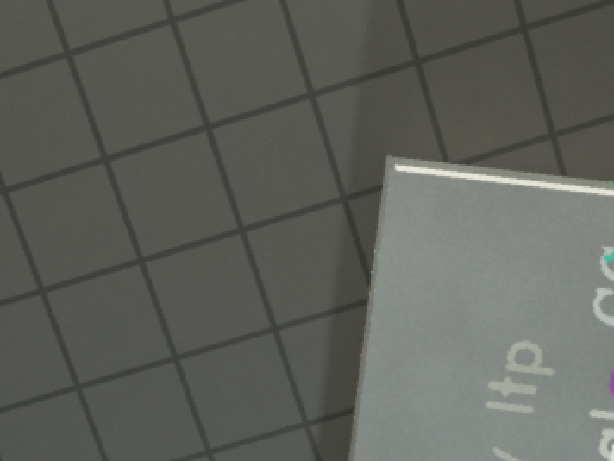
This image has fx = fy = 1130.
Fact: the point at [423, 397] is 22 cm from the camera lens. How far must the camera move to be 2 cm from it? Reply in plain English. It works out to 20 cm.
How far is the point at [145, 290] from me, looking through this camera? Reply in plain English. Measured from the camera, the point at [145, 290] is 24.2 cm away.
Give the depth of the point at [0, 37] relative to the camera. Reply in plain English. The distance between the lens and the point at [0, 37] is 23.4 cm.
